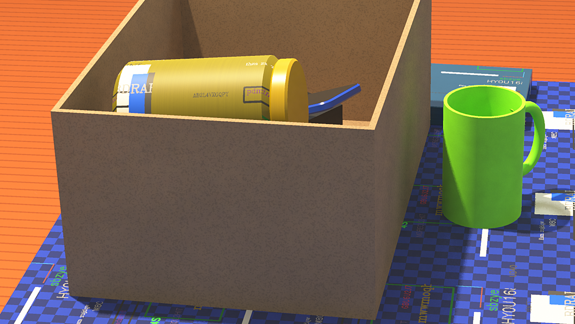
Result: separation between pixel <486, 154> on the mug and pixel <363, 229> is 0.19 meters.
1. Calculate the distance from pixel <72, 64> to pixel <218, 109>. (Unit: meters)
2.43 meters
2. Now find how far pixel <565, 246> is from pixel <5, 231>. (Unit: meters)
1.73 meters
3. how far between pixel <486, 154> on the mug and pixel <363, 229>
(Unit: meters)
0.19 meters
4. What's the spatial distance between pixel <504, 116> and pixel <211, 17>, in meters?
0.38 meters
